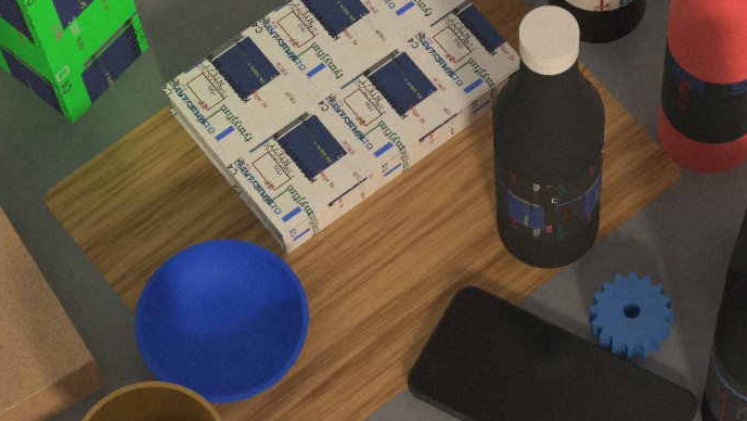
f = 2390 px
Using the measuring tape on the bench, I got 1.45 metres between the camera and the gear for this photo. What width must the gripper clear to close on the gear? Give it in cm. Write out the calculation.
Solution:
Distance from the camera = 145.0 cm, as given
Opposite edges: (590, 316), (672, 316)
Apparent span = 672 - 590 = 82 px
True span = distance from the camera * apparent span / focal length = 145.0 * 82 / 2390 = 5.0 cm
